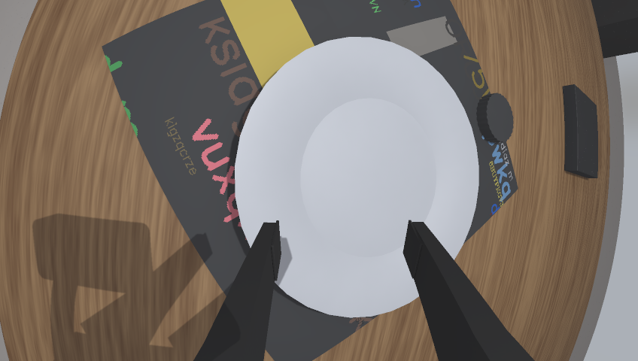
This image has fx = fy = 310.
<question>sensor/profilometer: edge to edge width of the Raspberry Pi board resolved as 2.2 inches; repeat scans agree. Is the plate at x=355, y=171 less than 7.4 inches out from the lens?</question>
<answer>No</answer>
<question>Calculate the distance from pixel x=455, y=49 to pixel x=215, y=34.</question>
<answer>9.2 inches</answer>
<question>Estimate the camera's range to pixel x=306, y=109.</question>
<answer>8.3 inches</answer>
